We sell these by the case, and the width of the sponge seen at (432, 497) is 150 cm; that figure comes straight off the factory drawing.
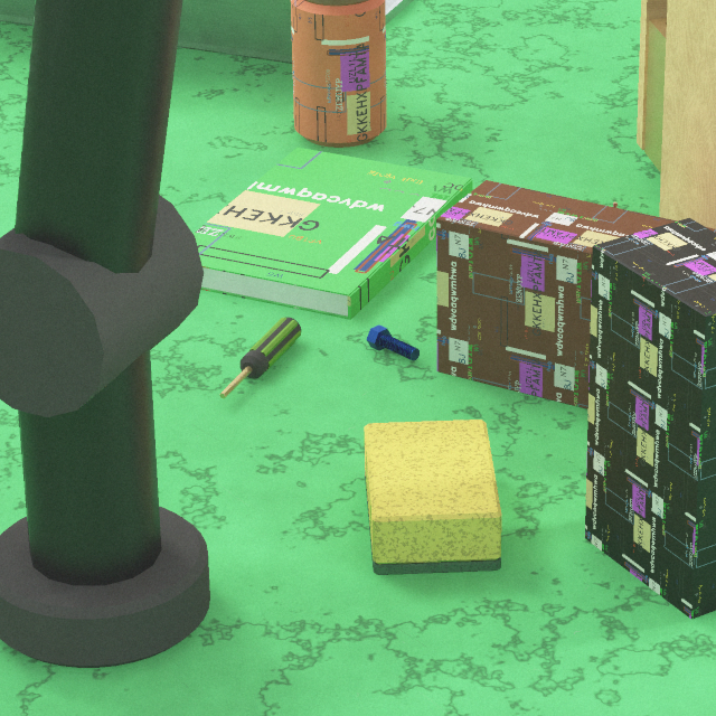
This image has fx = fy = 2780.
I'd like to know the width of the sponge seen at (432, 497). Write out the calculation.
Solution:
150 cm can't be right, so I'll go by the picture.
Depth ≈ 143.6 cm
Edges: (367, 499), (496, 494)
Size in pixels = √((496 - 367)² + (499 - 494)²) = 129 px
True size = depth × size in pixels / focal length = 143.6 × 129 / 2780 = 6.7 cm
